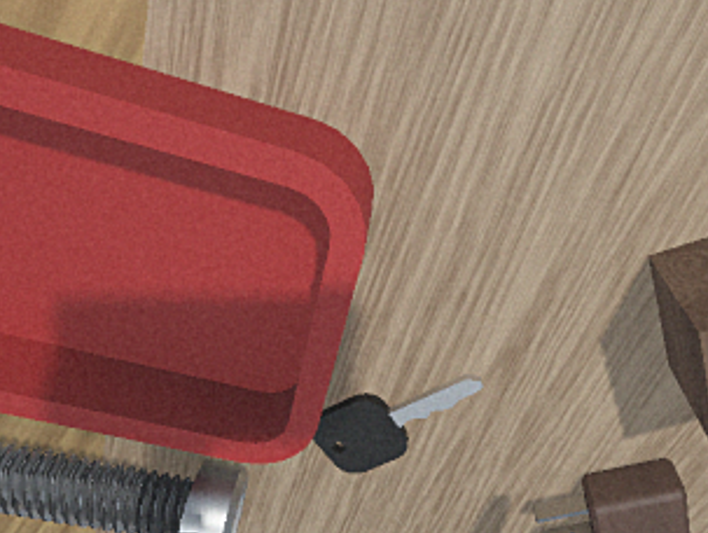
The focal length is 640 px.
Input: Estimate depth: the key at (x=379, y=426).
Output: 18.1 centimetres
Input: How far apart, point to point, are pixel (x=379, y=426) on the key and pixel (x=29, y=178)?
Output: 10.6 centimetres
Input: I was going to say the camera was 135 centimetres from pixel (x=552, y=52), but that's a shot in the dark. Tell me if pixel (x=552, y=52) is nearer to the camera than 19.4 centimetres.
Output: yes
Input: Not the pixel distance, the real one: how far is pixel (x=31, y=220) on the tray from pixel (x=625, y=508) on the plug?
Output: 17.4 centimetres
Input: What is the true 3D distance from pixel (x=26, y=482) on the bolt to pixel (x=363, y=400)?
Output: 9.5 centimetres
